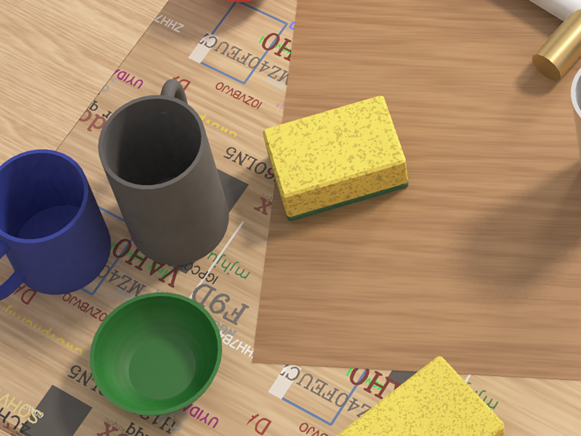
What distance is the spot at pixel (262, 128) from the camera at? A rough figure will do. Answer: The camera sees the spot at pixel (262, 128) at a depth of 1.4 m.
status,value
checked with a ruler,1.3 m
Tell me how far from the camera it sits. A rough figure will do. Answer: The depth of the spot at pixel (262, 128) is 1.3 m.
